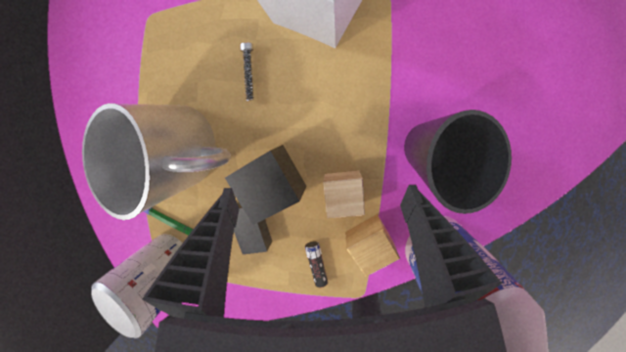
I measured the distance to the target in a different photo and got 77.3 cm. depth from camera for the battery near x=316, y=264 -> 23 cm
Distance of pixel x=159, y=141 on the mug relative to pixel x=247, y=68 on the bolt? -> 10.2 cm
